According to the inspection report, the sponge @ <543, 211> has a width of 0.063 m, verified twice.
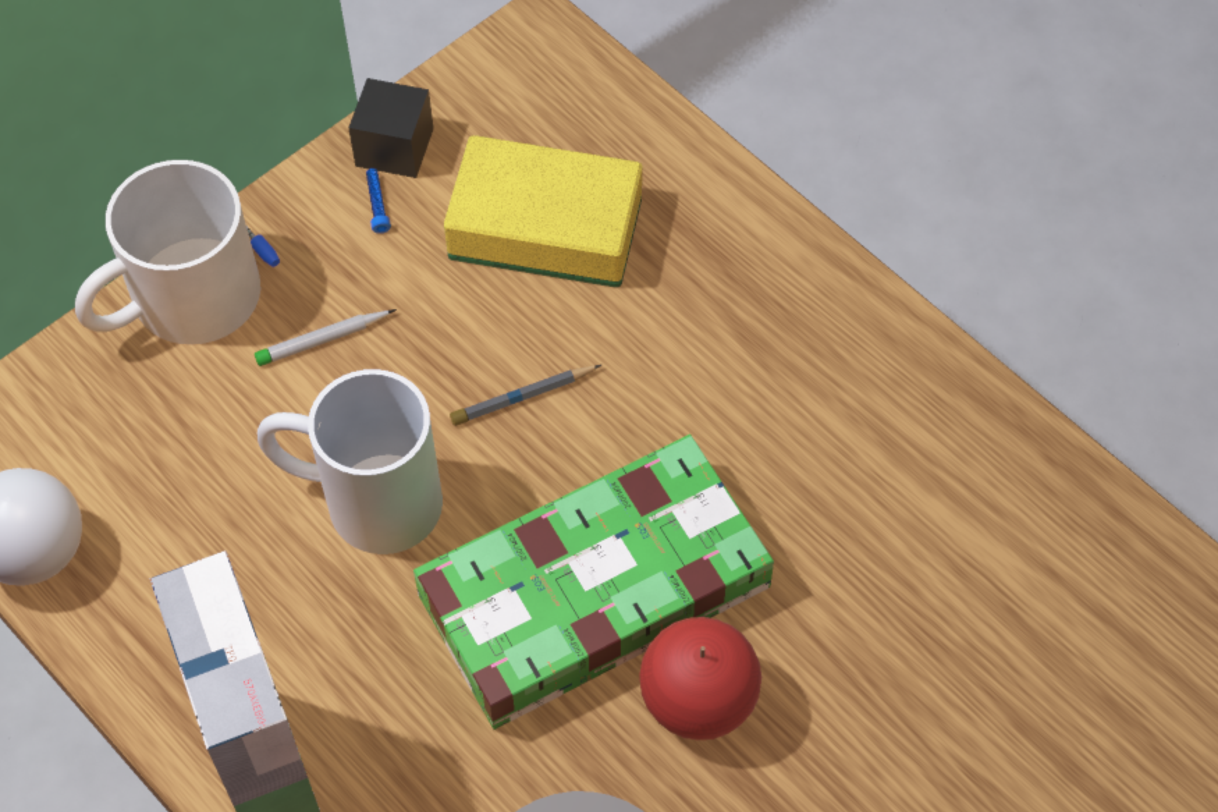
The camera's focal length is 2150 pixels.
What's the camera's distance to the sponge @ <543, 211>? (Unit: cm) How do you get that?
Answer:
Real span = 6.3 cm (from the question)
Opposite edges: (532, 273), (553, 148)
Span in the image = √((553 − 532)² + (273 − 148)²) = 127 px
Distance from the camera = focal length × real span ÷ span in the image = 2150 × 6.3 ÷ 127 = 106.7 cm
